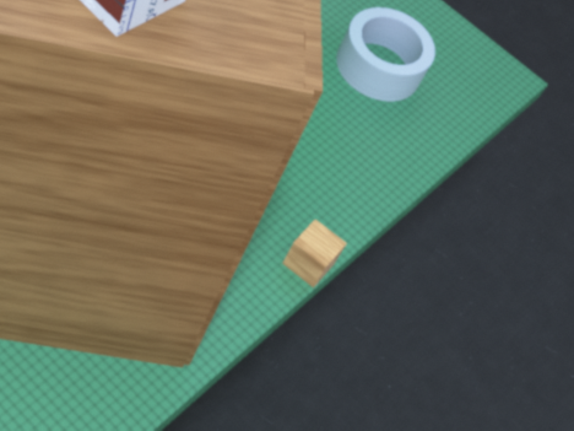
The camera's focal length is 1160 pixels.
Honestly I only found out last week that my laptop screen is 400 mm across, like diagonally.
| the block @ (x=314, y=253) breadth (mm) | 44 |
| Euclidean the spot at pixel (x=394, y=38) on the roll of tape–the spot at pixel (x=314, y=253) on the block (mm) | 366 |
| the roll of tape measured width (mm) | 103 |
